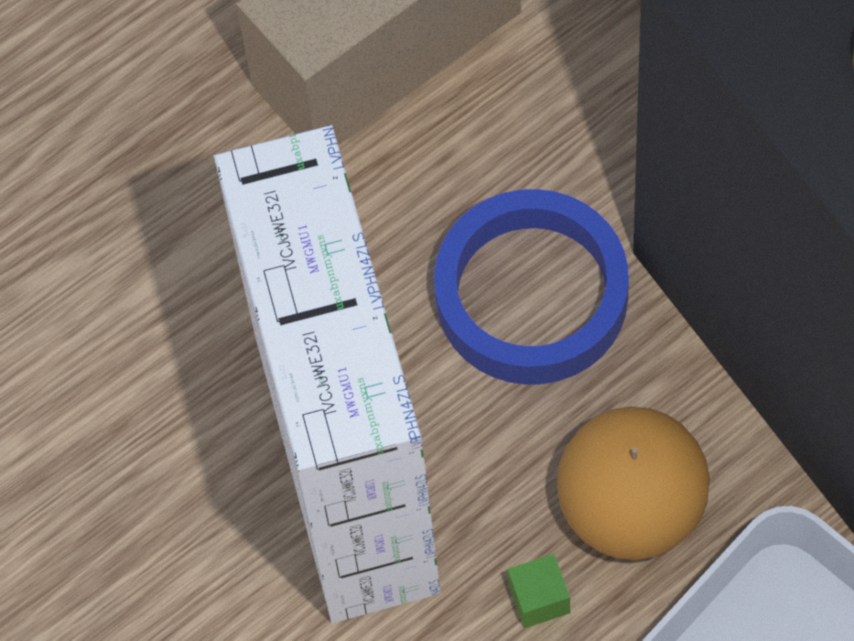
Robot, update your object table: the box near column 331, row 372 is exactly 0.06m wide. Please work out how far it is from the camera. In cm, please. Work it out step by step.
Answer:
True span = 6.0 cm (as stated)
Endpoints: (270, 389), (397, 355)
Span in the image = √((397 - 270)² + (389 - 355)²) = 131 px
Focal length ≈ 3320 px
Distance = focal length · true span / span in the image = 3320 · 6.0 / 131 = 152.1 cm
